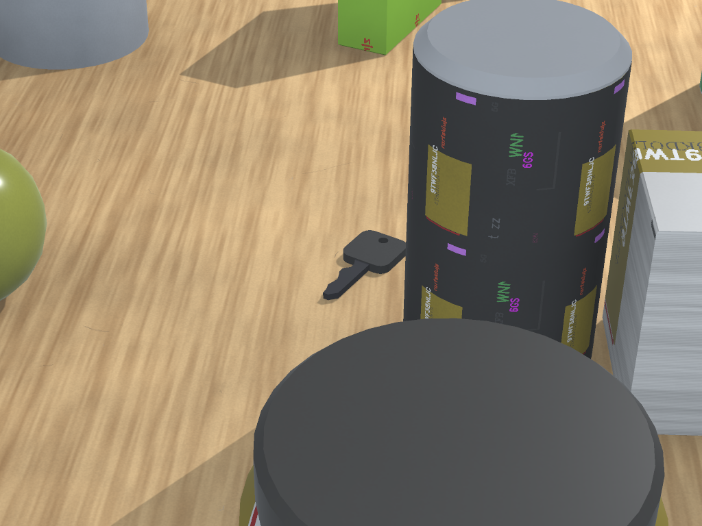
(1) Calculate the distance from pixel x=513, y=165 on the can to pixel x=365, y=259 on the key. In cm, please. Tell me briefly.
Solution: Pixel x=513, y=165 on the can and pixel x=365, y=259 on the key are 13 cm apart.
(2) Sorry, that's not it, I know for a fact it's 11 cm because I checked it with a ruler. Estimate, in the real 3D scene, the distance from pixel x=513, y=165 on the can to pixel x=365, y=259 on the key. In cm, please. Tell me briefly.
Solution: Going straight from pixel x=513, y=165 on the can to pixel x=365, y=259 on the key covers 11 cm.
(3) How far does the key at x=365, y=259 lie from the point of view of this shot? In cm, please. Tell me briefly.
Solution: The key at x=365, y=259 sits 43 cm from the camera.
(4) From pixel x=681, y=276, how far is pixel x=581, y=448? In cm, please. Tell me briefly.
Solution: The Euclidean distance from pixel x=681, y=276 to pixel x=581, y=448 measures 13 cm.
